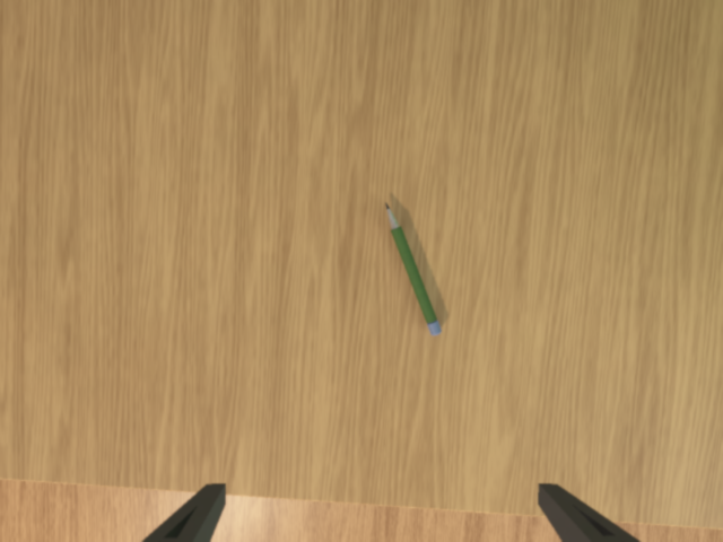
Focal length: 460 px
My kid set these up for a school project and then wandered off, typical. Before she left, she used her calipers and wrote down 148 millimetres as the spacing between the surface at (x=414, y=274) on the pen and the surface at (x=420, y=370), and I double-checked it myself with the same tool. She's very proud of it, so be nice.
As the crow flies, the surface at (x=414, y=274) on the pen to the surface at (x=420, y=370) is 148 millimetres.
